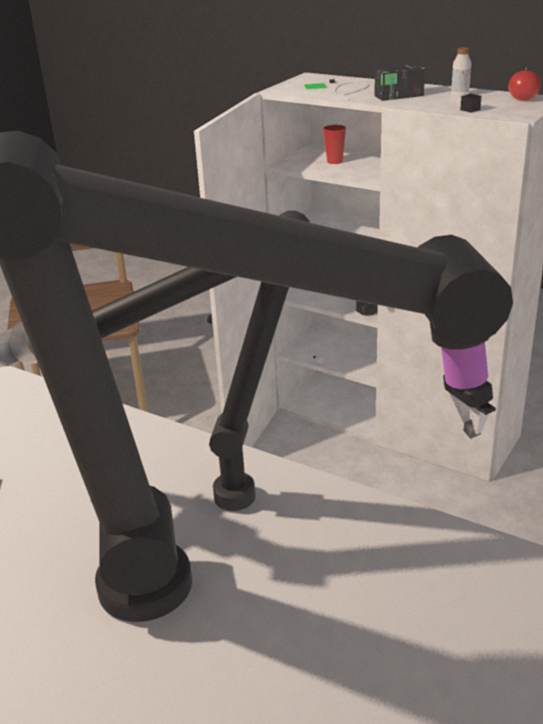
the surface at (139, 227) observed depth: 935 millimetres.
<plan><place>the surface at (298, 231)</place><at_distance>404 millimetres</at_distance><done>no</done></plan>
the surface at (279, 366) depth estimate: 3046 millimetres.
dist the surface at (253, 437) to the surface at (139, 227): 2060 millimetres.
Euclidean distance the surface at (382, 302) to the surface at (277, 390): 2034 millimetres.
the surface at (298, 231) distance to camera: 1001 millimetres.
